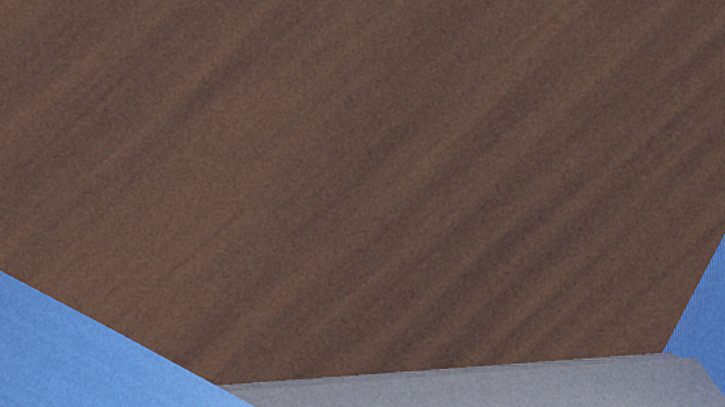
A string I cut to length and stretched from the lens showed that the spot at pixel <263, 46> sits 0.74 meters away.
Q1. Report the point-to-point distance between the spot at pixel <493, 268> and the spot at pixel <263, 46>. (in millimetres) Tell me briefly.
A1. 69 millimetres

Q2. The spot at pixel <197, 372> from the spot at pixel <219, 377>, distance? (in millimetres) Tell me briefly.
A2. Straight line: 5 millimetres.

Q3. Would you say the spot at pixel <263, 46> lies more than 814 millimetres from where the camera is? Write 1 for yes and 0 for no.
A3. 0

